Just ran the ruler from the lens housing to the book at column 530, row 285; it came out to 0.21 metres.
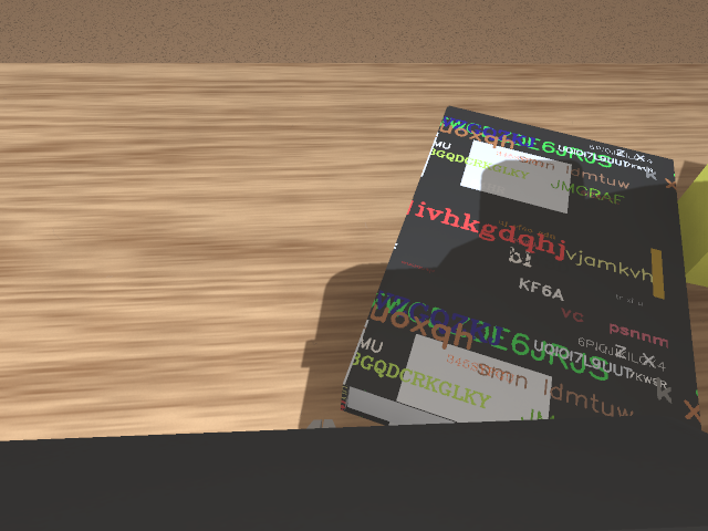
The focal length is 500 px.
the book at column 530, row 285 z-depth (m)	0.21
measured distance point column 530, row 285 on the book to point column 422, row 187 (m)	0.071
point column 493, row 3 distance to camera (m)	2.22
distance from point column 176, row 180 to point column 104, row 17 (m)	2.122
